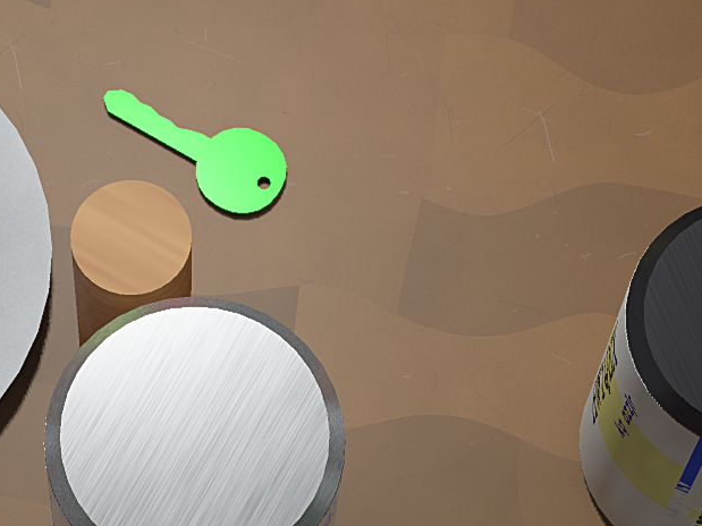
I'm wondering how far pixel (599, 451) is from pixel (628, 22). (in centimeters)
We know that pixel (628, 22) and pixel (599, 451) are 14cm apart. 14
